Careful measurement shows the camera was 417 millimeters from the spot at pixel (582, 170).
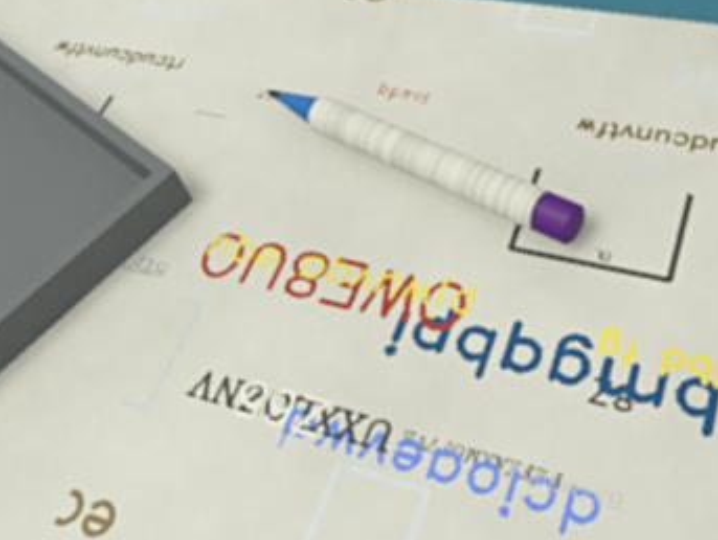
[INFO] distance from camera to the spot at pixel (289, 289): 417 millimeters
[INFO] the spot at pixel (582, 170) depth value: 417 millimeters
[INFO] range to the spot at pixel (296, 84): 483 millimeters
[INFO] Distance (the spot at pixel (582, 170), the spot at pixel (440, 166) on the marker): 61 millimeters
